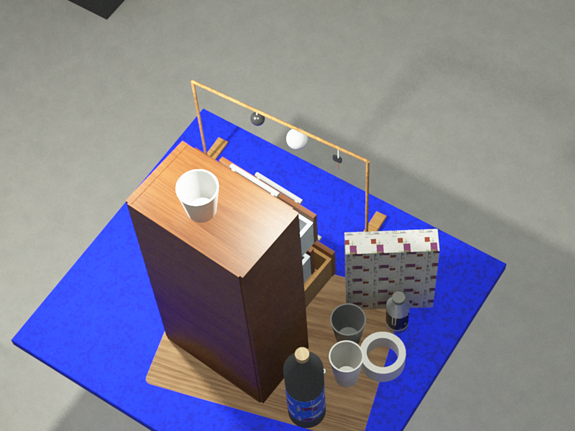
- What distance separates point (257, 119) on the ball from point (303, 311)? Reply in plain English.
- I'd say 0.47 meters.
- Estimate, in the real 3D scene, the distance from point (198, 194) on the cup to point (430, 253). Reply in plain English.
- 0.61 meters or so.
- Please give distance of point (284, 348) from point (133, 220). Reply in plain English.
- approx 0.52 meters
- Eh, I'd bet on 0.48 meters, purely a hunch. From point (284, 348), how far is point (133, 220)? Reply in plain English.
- The distance is about 0.52 meters.
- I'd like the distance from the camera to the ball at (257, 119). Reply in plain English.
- The camera is 2.89 meters from the ball at (257, 119).
